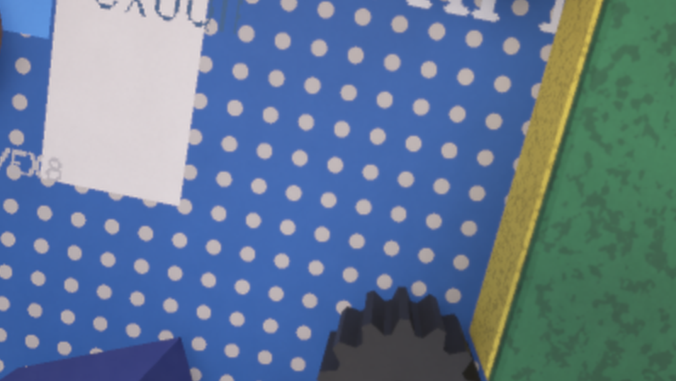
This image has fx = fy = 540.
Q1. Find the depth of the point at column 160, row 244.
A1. 14.5cm

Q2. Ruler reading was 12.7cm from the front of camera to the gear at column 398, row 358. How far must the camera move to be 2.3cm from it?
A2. 10.4cm

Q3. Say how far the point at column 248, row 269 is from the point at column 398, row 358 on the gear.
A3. 5.1cm

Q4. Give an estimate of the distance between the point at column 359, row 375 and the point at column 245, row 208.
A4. 5.5cm

